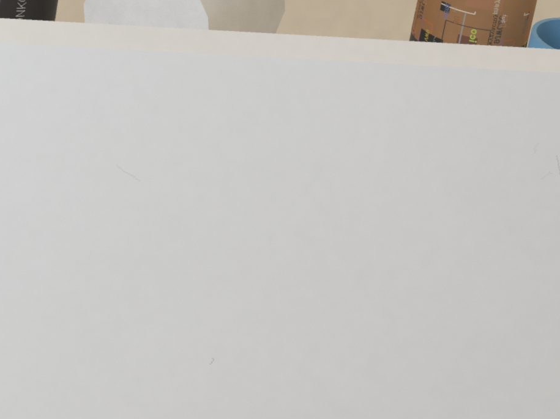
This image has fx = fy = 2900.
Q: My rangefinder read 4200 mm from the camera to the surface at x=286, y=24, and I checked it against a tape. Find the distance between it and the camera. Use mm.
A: 4200 mm
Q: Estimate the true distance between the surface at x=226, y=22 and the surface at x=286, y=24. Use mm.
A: 2586 mm
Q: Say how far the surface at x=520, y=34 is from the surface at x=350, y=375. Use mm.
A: 914 mm
